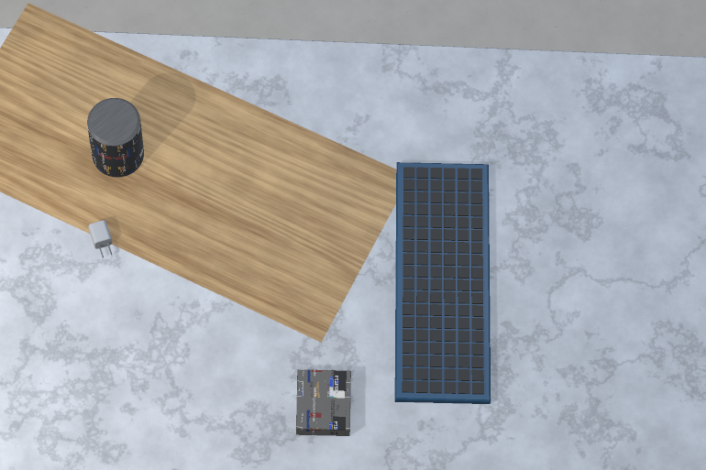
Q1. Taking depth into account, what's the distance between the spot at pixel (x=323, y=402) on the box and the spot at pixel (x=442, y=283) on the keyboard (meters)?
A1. 0.25 meters.

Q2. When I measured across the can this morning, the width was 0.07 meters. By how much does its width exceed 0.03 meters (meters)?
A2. 0.04 meters.

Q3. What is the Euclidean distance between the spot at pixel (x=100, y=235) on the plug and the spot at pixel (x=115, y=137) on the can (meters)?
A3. 0.14 meters.

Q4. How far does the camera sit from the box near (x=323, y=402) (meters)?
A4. 3.31 meters.

